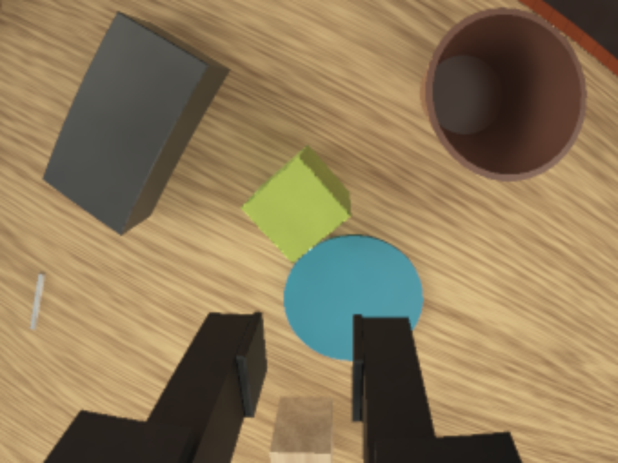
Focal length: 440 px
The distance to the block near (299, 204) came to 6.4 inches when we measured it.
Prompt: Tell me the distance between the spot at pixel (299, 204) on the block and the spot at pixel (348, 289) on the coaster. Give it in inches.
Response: 2.7 inches

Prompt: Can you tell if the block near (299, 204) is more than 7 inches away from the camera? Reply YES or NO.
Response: NO

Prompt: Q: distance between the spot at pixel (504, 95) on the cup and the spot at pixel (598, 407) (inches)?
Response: 8.5 inches

